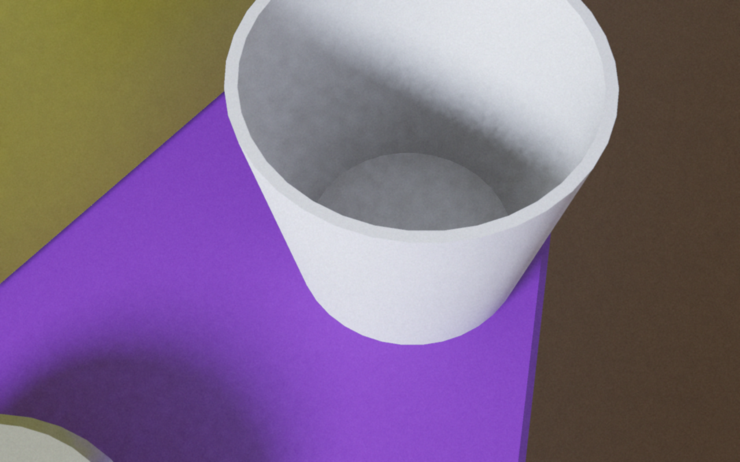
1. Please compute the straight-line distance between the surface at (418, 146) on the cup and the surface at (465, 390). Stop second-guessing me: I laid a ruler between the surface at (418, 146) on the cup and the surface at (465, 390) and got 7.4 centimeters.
7.4 centimeters.
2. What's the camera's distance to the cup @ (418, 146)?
35.4 centimeters.
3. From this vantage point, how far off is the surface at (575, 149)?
29.4 centimeters.
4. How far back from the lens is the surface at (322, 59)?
31.9 centimeters.
